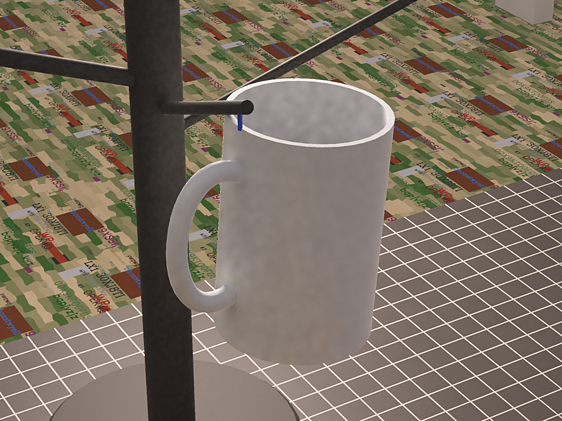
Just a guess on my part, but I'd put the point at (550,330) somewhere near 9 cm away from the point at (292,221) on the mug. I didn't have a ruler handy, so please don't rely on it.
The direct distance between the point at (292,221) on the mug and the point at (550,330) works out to 38 cm.
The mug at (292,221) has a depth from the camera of 64.9 cm.
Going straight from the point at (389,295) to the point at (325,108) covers 33.2 cm.
